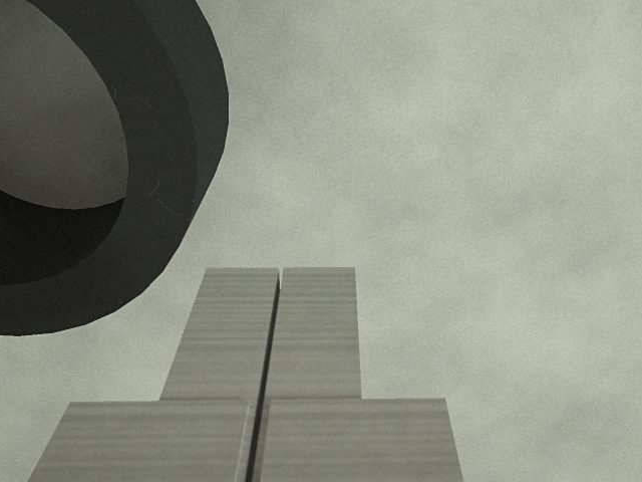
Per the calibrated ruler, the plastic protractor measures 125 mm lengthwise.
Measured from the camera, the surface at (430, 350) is 225 mm away.
